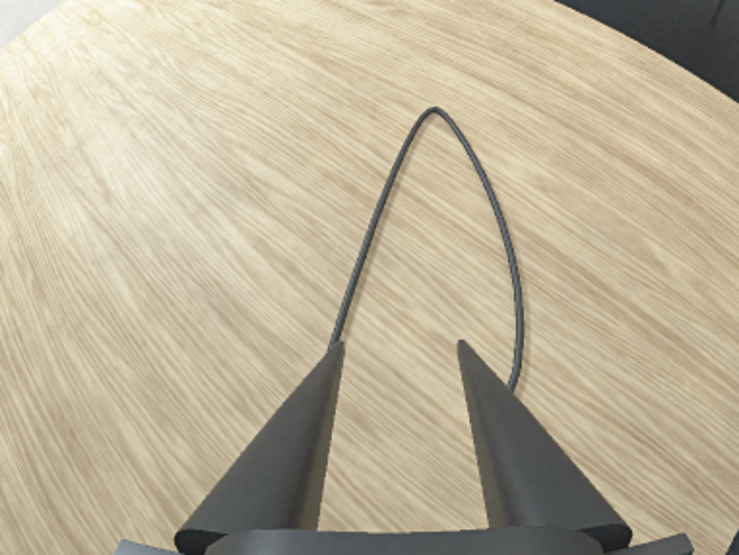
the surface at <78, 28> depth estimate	0.496 m.
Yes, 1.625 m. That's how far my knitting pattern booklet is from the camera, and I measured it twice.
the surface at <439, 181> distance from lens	0.308 m.
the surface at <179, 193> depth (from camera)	0.324 m.
